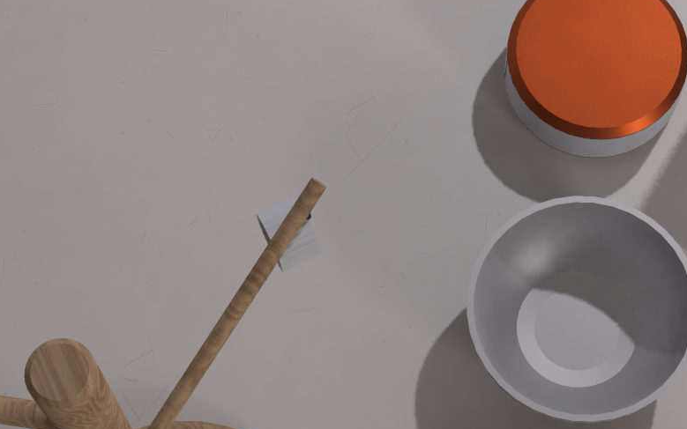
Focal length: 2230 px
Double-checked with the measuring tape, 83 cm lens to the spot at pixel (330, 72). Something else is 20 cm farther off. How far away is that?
103 cm
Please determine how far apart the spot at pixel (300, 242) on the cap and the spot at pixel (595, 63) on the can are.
22.8 cm
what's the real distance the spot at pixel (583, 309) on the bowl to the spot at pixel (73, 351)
34.2 cm
